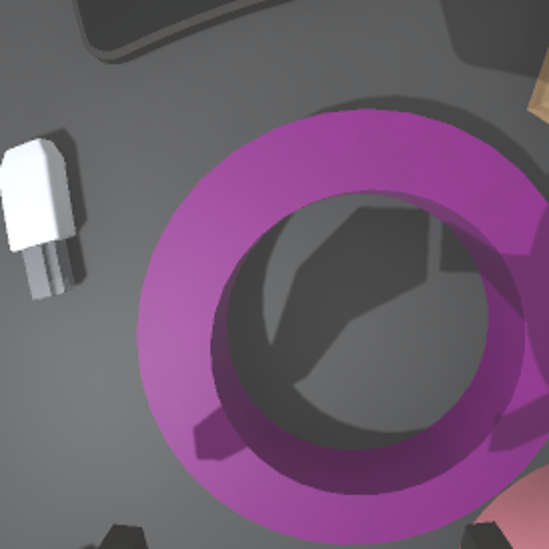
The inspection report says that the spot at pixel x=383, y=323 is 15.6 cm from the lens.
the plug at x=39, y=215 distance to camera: 14.2 cm.
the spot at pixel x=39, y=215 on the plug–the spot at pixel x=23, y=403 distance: 8.5 cm.
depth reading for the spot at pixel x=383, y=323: 15.6 cm.
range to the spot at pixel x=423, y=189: 11.9 cm.
